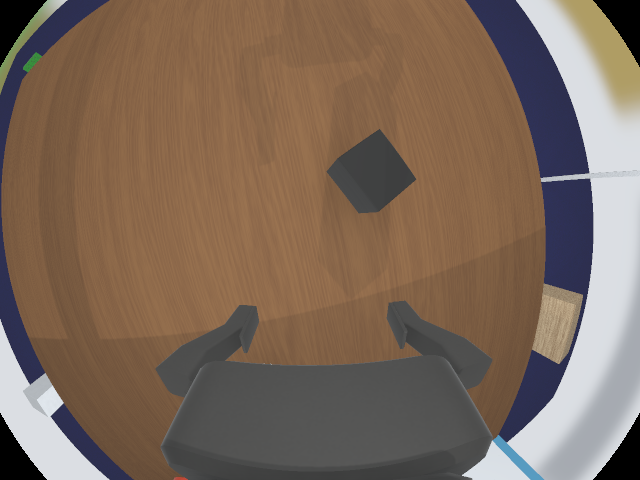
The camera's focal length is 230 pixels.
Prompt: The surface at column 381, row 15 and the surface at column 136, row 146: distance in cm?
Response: 28.6cm

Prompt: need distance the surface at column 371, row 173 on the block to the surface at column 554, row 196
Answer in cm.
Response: 261.1cm

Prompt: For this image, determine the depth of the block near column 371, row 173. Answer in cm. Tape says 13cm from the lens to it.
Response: 13cm

